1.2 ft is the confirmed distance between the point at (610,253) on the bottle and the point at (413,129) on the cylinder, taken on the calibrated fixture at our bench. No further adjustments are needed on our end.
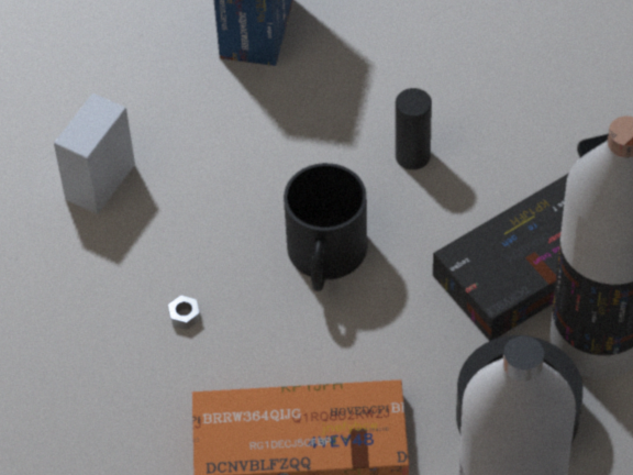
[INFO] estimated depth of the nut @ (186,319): 7.8 ft.
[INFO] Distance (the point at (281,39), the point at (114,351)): 1.5 ft.
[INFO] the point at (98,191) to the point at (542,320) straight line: 1.7 ft.
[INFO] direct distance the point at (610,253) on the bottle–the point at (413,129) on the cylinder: 1.2 ft.
